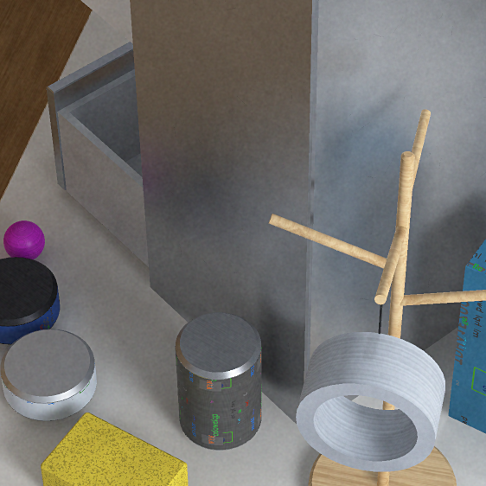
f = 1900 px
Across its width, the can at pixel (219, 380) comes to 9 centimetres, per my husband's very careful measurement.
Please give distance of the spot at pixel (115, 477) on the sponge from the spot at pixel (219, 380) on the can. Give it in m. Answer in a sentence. Between the spot at pixel (115, 477) on the sponge and the spot at pixel (219, 380) on the can, the distance is 0.15 meters.
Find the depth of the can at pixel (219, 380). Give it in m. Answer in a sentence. In camera coordinates, the can at pixel (219, 380) has a depth of 1.98 meters.
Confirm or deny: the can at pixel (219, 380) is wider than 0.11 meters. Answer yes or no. no
